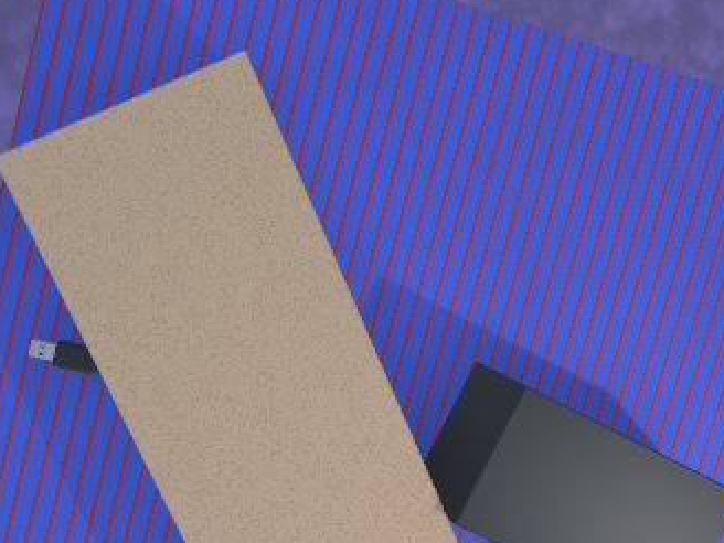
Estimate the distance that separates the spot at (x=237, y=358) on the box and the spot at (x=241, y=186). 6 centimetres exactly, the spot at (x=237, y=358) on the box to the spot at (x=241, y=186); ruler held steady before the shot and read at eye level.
6 centimetres

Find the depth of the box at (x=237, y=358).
roughly 29 centimetres

